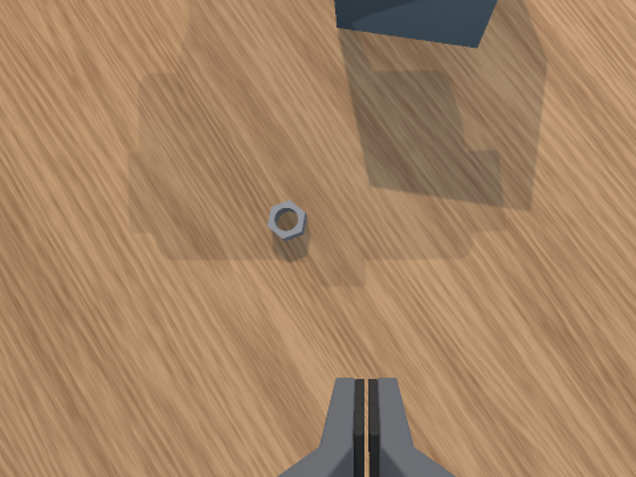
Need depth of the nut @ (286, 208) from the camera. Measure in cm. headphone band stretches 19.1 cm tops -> 18 cm
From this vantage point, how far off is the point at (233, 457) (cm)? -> 17.3 cm
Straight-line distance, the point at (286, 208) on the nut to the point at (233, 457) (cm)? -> 9.1 cm
